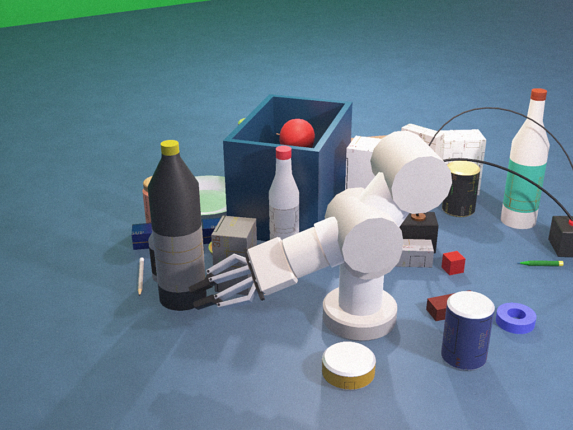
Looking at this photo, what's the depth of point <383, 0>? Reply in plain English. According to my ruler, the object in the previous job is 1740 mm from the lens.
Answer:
3655 mm from the camera.
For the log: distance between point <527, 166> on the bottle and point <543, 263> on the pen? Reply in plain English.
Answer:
I get 210 mm.
